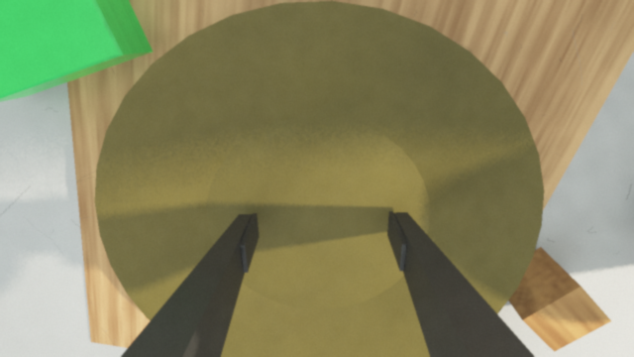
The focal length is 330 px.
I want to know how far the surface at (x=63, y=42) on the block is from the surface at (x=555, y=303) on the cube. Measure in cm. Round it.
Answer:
~20cm
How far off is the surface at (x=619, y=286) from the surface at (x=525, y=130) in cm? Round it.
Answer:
~12cm
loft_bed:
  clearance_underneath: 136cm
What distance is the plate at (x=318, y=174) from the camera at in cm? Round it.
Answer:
~14cm
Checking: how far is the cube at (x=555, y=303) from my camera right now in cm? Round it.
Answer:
~14cm
